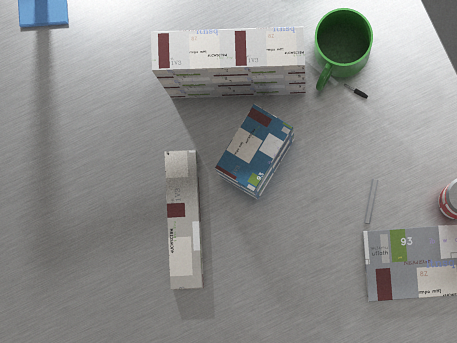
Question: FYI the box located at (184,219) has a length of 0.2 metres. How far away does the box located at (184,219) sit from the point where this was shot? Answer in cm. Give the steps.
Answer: Real span = 20.0 cm (your figure)
Edge pixels: (180, 150), (187, 288)
Span in the image = √((187 − 180)² + (288 − 150)²) = 138 px
Focal length ≈ 1550 px
Distance = focal length × real span ÷ span in the image = 1550 × 20.0 ÷ 138 = 224.6 cm
